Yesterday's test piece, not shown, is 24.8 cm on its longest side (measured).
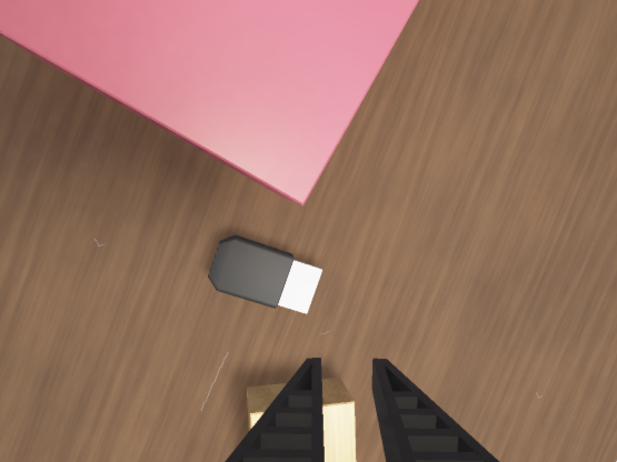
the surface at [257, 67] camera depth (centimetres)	19.3
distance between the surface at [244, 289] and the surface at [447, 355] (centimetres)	12.3
